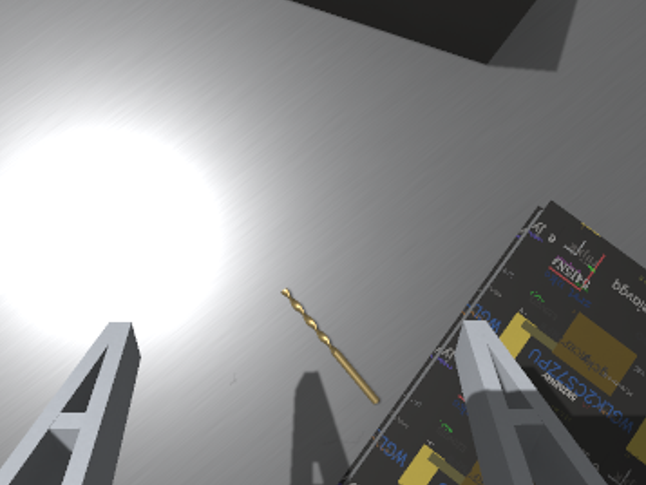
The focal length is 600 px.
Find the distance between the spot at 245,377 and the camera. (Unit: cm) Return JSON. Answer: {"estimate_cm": 25}
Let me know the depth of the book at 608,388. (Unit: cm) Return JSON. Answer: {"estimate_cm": 24.2}
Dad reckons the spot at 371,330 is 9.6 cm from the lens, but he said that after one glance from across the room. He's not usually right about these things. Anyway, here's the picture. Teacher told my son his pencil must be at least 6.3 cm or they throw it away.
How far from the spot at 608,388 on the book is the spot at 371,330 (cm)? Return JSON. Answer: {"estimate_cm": 9.6}
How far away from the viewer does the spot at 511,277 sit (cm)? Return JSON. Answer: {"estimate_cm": 24.6}
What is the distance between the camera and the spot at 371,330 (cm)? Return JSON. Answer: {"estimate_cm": 25.5}
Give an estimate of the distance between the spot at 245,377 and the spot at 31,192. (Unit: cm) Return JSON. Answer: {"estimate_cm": 12.1}
